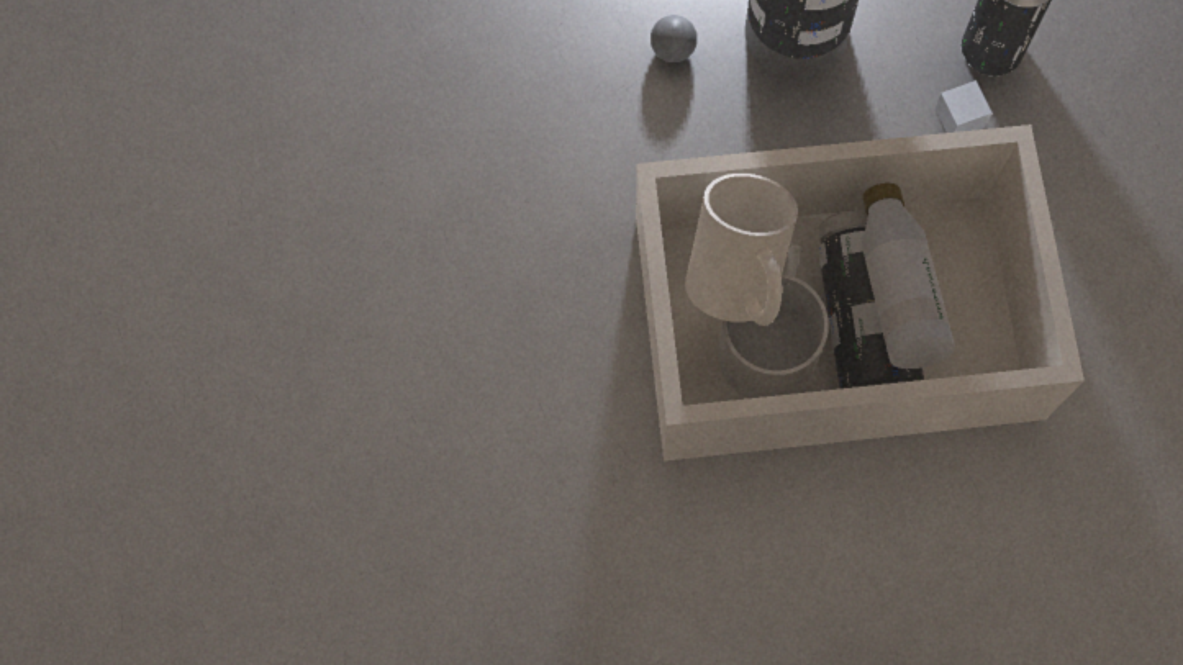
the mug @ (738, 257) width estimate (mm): 65
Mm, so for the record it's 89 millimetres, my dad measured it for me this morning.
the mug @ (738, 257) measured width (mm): 89
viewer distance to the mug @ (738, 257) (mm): 1615
